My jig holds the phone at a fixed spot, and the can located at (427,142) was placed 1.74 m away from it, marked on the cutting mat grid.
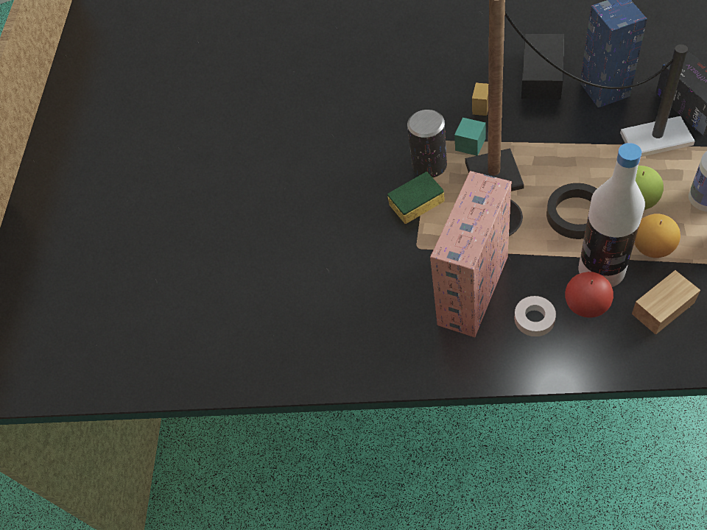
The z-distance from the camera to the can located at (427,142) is 1.74 m.
